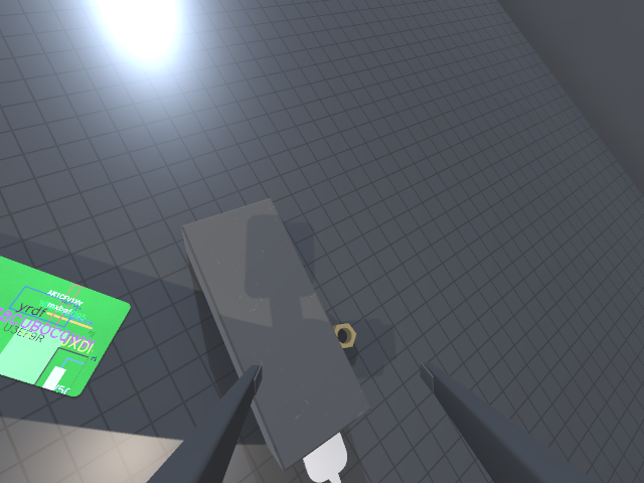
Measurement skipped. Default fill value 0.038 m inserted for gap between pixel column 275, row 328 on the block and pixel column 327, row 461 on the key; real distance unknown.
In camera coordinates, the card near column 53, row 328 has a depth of 0.18 m.
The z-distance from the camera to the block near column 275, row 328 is 0.171 m.
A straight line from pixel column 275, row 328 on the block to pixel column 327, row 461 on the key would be 0.1 m long.
